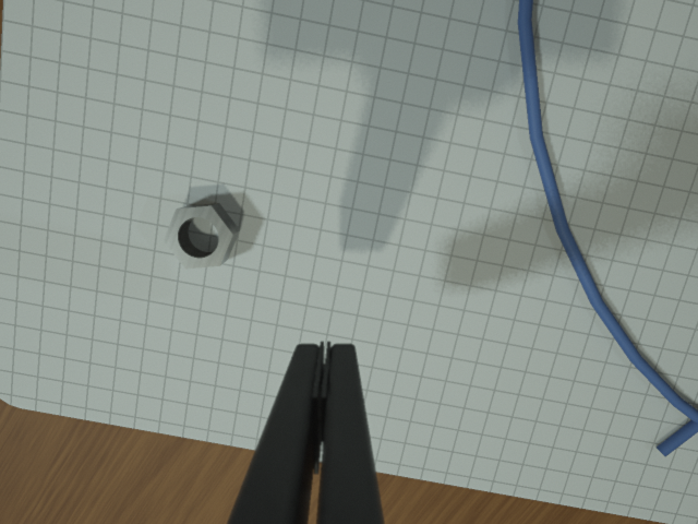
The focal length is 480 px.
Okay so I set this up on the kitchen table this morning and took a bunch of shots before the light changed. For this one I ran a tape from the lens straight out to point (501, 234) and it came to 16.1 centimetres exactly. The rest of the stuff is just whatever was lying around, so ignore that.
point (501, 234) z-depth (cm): 16.1
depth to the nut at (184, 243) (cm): 15.6
